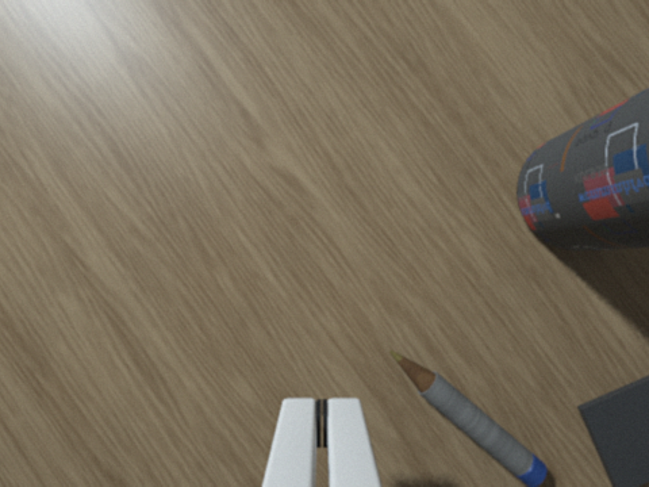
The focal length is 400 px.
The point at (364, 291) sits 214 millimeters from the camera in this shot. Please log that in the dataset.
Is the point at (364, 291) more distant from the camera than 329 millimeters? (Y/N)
N
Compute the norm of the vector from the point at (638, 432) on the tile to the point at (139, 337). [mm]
261
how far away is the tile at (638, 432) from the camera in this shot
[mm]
209
